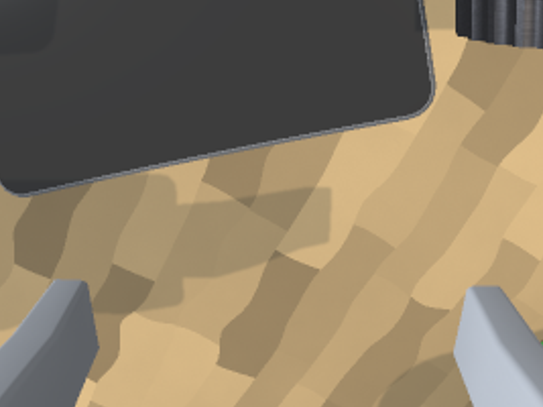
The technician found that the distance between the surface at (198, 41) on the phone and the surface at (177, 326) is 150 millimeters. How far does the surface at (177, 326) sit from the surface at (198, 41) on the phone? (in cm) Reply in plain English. It comes to 15 cm.
